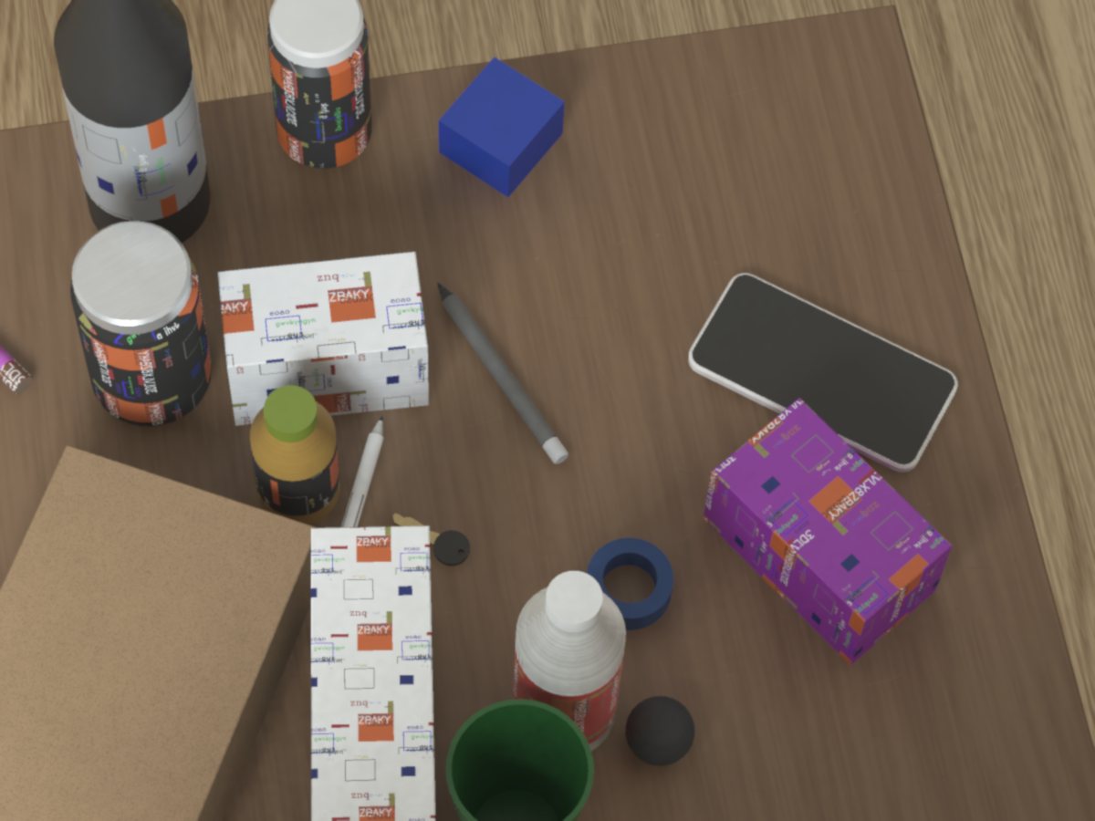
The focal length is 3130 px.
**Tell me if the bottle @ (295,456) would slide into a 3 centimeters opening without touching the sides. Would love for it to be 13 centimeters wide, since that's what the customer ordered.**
nope

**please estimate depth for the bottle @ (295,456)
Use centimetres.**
178

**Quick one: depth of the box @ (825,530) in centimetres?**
179

